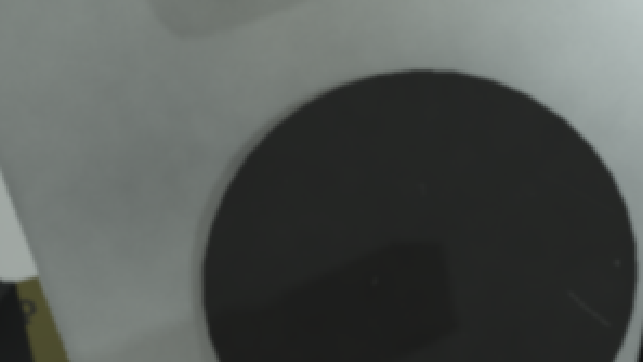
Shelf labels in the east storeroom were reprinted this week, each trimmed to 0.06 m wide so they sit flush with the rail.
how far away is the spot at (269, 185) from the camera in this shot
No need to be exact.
Maybe 0.15 m.
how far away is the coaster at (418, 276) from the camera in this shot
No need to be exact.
About 0.16 m from the camera.
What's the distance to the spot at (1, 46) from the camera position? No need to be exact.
Its depth is about 0.15 m.
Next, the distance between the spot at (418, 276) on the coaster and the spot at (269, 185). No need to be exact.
Just about 0.04 m.
